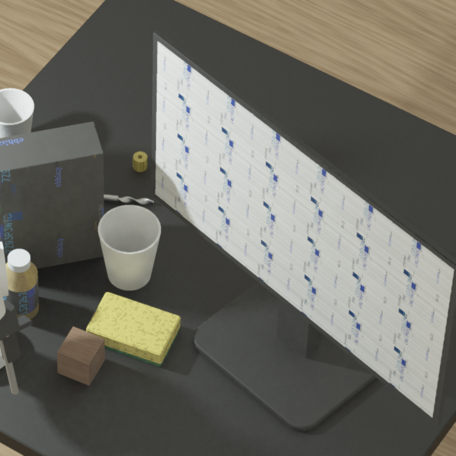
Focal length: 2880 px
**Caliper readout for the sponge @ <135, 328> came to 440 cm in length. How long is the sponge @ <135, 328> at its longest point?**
440 cm can't be right. It looks like about 11 cm.

